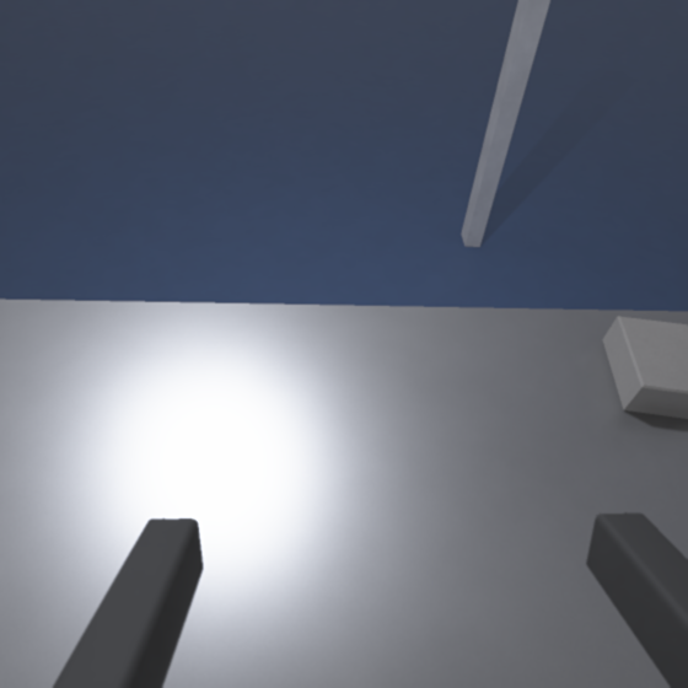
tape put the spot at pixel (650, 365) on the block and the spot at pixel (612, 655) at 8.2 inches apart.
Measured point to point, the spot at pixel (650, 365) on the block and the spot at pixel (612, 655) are 8.2 inches apart.
